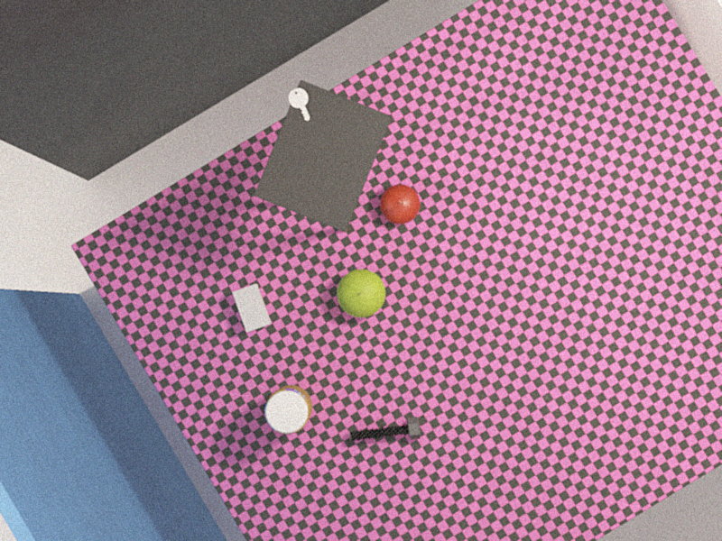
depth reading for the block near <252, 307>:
2.08 m
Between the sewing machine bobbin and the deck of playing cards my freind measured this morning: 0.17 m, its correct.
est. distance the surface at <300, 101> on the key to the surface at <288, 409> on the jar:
0.47 m
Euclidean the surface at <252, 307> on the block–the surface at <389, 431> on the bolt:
0.3 m
